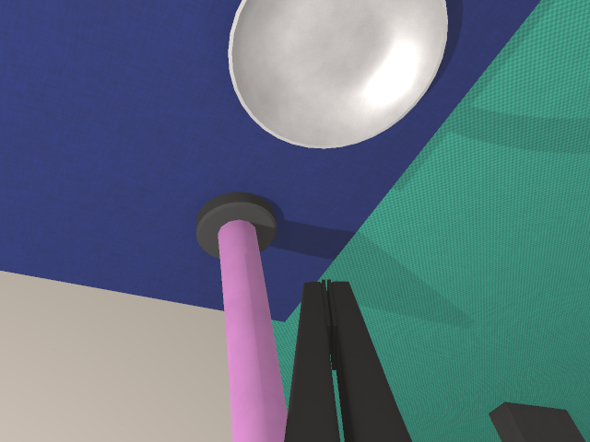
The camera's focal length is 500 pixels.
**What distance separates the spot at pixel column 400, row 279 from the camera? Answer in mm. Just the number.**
1912

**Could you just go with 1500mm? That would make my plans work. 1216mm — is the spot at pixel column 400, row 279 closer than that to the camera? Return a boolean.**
False

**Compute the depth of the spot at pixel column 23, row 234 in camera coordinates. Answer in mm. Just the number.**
525

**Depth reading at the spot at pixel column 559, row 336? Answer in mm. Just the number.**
2463

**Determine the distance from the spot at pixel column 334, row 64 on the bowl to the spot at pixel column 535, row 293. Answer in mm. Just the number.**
2026

